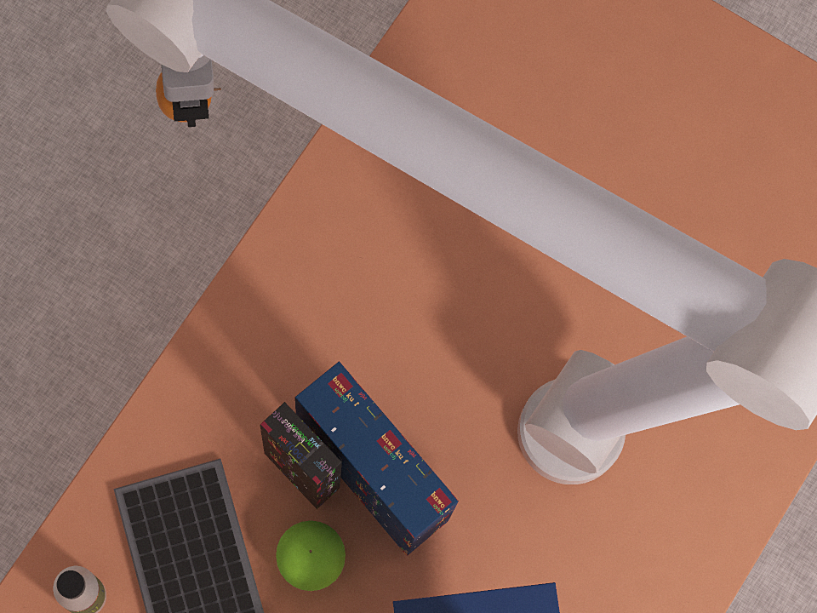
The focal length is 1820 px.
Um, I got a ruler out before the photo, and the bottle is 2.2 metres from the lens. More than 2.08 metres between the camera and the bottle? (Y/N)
Y.
